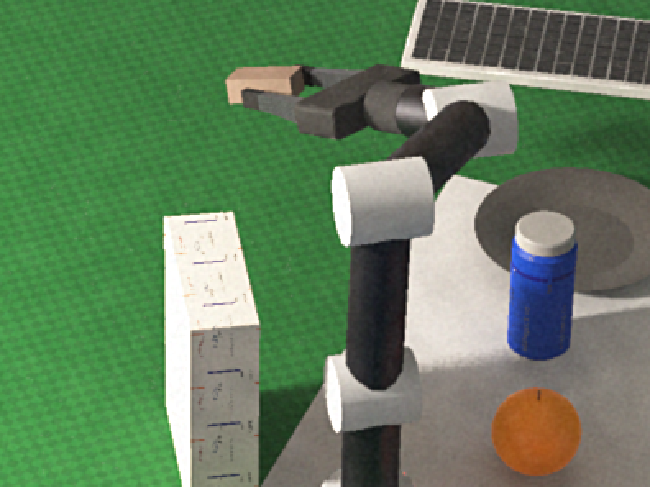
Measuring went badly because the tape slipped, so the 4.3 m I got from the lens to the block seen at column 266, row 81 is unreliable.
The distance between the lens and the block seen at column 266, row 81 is 3.8 m.
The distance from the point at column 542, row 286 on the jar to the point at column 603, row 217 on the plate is 0.26 m.
